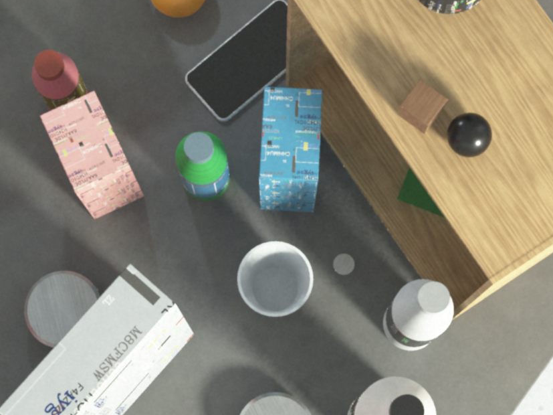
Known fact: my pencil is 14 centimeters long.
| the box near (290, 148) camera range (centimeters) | 138 |
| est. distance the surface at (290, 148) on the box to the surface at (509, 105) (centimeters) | 24 |
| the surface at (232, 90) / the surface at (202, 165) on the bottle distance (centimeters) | 17 |
